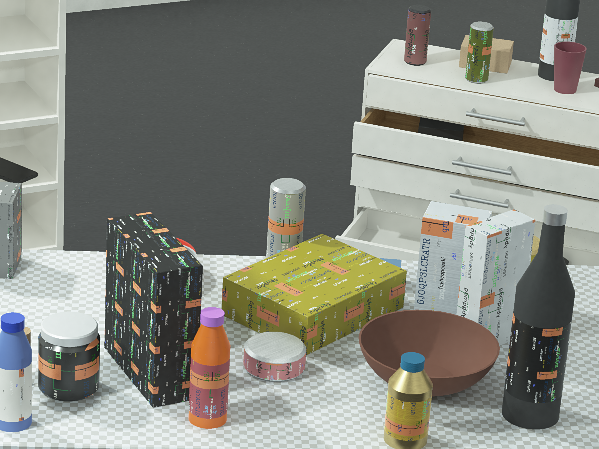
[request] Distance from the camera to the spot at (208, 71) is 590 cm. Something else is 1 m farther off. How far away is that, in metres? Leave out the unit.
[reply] 6.9
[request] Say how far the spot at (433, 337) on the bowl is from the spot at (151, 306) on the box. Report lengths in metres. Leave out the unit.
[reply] 0.44
